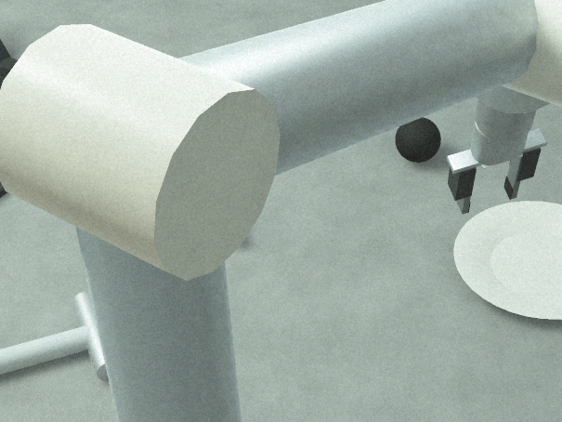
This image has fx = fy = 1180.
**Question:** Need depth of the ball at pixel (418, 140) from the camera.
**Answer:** roughly 144 centimetres

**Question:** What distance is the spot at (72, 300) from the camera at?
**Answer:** roughly 127.8 centimetres

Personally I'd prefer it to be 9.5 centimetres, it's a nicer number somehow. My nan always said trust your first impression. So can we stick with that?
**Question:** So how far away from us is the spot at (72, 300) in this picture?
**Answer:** roughly 127.8 centimetres

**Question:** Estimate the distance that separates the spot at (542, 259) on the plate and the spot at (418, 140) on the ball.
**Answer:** roughly 21.9 centimetres

